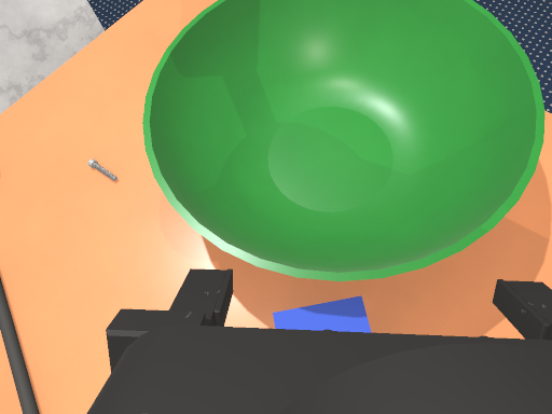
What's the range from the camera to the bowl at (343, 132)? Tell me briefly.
Somewhere near 21.6 centimetres.
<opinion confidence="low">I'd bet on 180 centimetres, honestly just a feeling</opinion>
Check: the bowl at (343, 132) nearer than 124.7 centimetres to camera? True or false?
true
